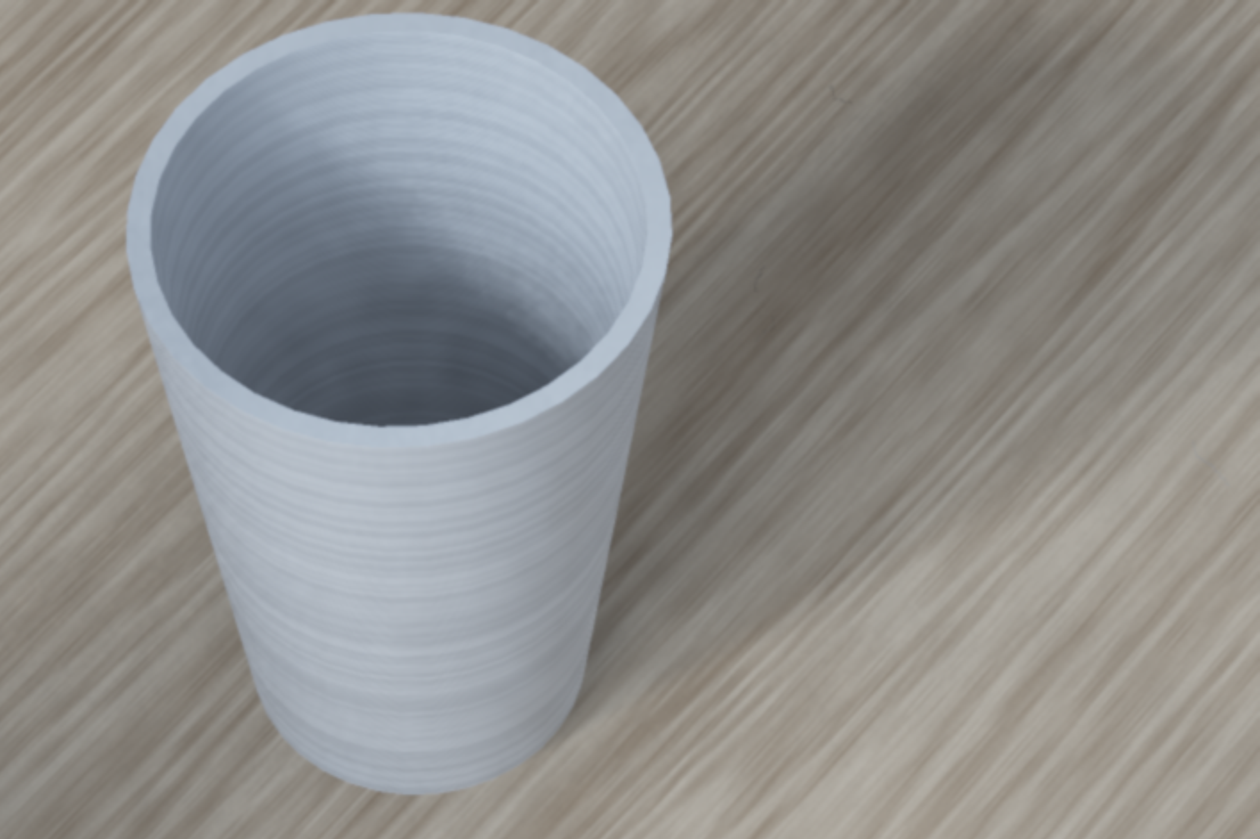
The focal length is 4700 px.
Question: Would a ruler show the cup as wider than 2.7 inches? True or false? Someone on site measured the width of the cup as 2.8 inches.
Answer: True

